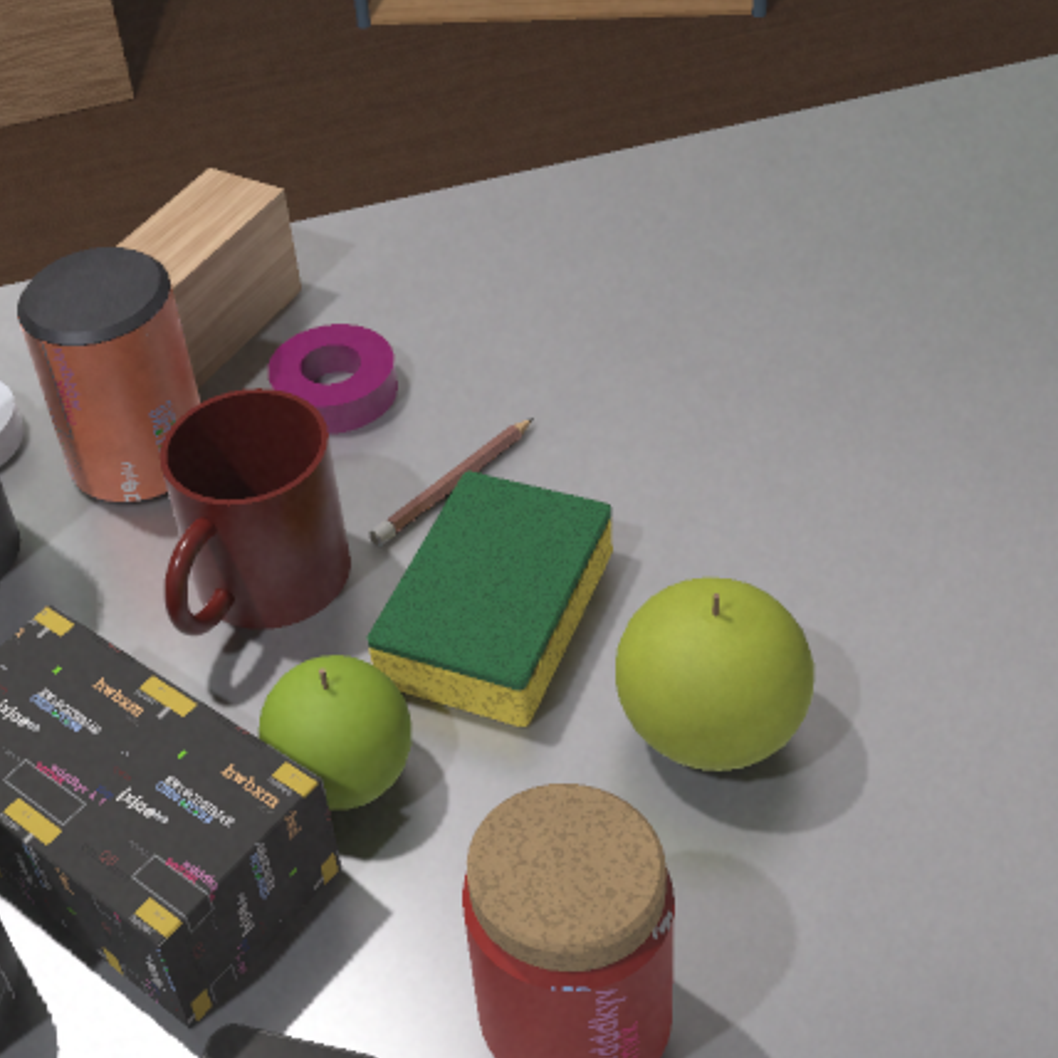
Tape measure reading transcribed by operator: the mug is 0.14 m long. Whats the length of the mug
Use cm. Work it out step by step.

True size = 14.0 cm (as stated)
There's nothing to calculate: the length is 14.0 cm.
